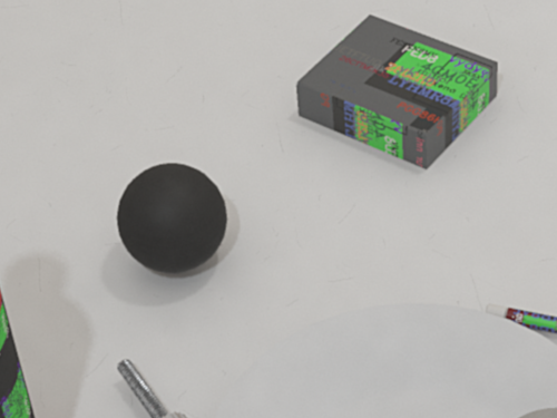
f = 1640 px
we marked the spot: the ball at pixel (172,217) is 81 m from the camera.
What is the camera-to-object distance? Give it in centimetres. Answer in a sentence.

Roughly 81 centimetres. The 81 m figure must have the wrong number or unit.

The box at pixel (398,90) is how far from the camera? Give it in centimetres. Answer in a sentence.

It's roughly 91 centimetres from the lens.

